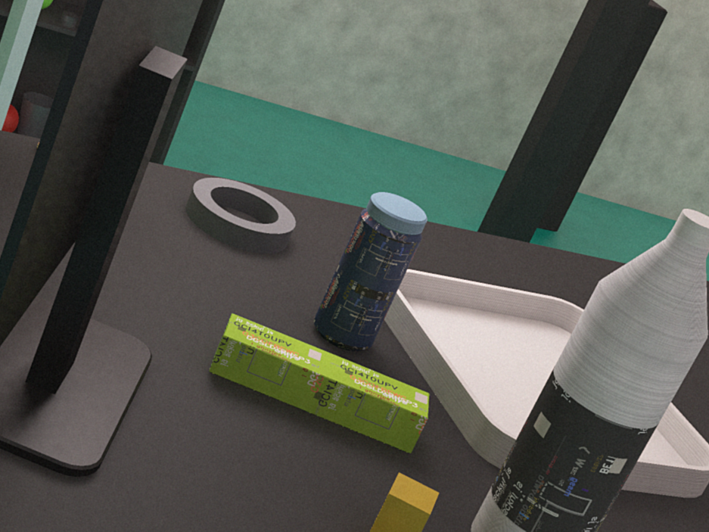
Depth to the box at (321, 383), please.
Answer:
About 128.6 cm.
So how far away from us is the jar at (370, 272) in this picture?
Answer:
About 138.9 cm.
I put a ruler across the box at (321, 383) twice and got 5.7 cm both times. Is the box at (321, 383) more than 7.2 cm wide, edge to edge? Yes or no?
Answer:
No.
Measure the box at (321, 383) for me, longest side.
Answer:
About 19.5 cm.
